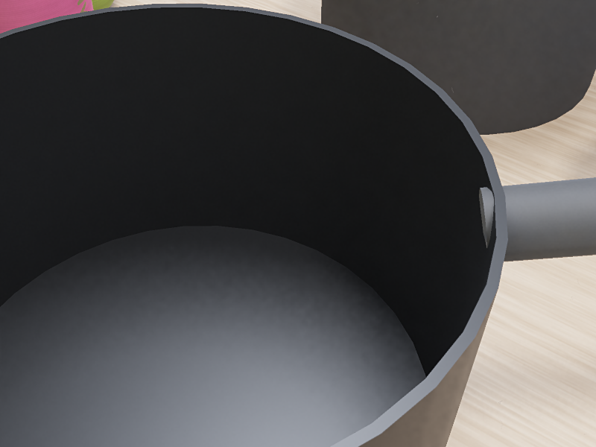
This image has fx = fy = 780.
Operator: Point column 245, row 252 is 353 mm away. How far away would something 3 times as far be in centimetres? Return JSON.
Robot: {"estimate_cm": 105.9}
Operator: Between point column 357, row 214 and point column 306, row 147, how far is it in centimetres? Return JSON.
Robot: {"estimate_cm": 3.4}
